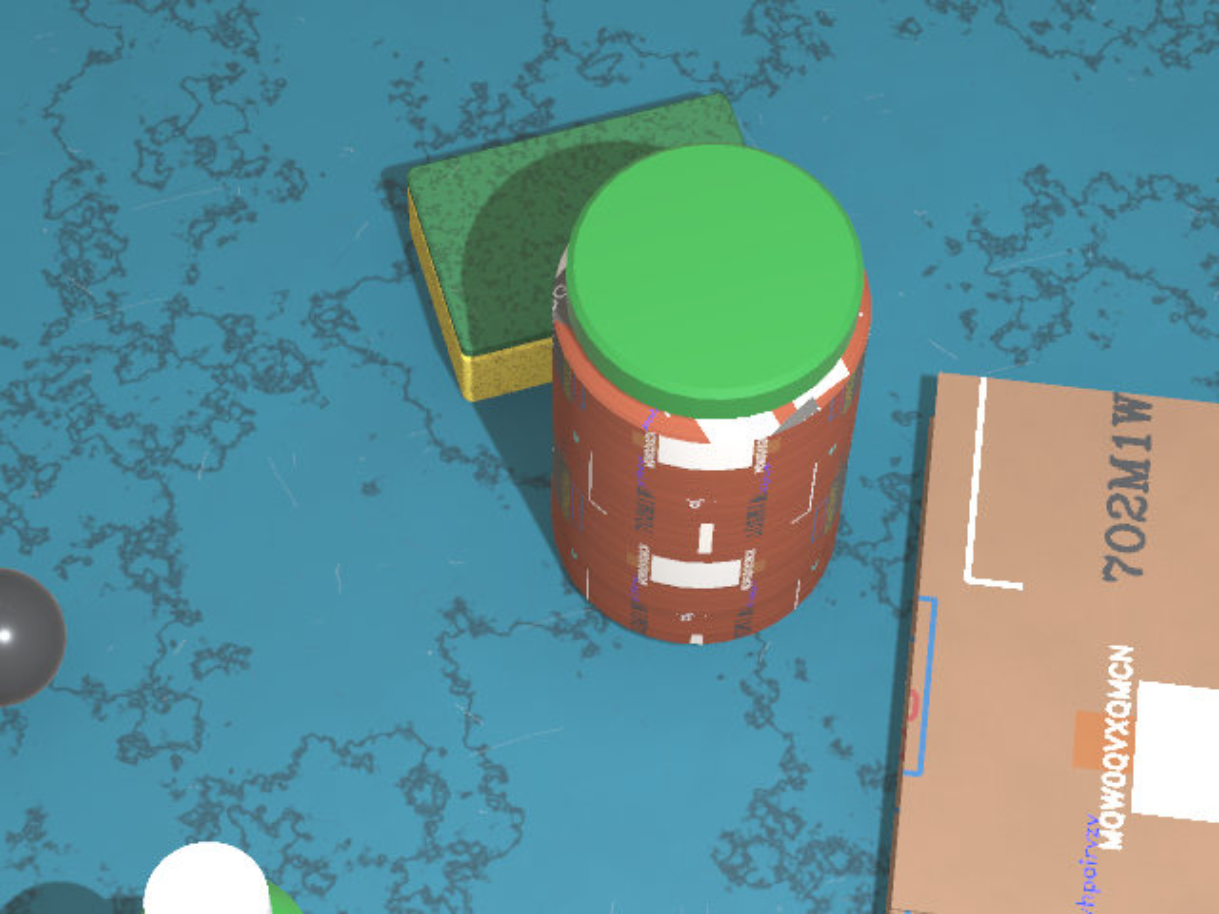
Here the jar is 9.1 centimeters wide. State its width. 9.1 centimeters
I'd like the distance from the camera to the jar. Approx. 103.7 centimeters
